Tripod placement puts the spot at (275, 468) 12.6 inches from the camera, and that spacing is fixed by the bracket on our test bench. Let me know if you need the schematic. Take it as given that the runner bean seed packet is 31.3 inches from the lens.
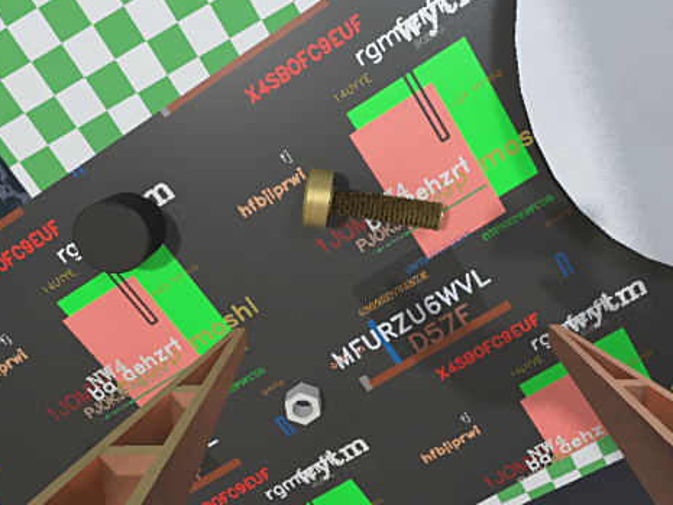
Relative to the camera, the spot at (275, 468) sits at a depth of 12.6 inches.
